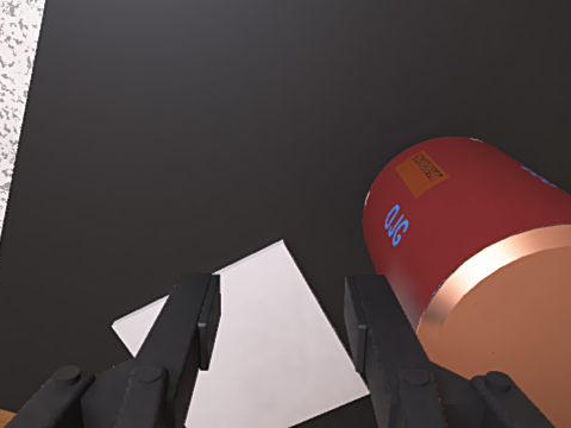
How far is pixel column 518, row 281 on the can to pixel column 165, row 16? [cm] ~16.5 cm
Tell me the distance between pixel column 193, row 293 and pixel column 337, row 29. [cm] ~13.4 cm
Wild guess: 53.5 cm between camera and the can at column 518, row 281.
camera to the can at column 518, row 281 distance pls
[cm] ~13.8 cm
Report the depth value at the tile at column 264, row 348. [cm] ~26.9 cm
